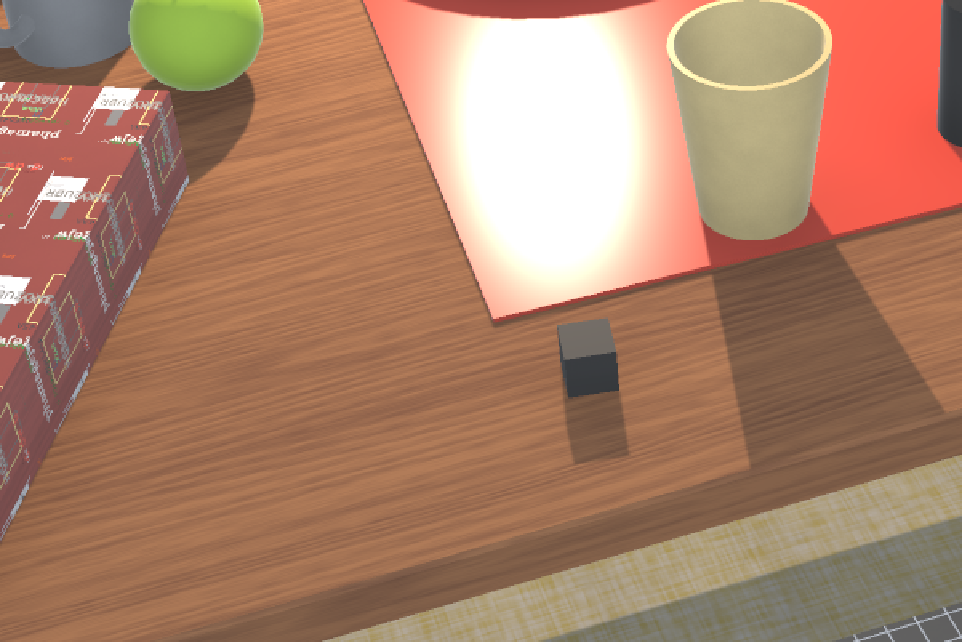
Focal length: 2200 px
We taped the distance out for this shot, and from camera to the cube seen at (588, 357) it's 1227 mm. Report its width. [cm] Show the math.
Depth = 122.7 cm (given)
Edges: (560, 362), (616, 353)
Span in pixels = √((616 − 560)² + (362 − 353)²) = 57 px
Actual span = depth × span in pixels ÷ focal length = 122.7 × 57 ÷ 2200 = 3.2 cm
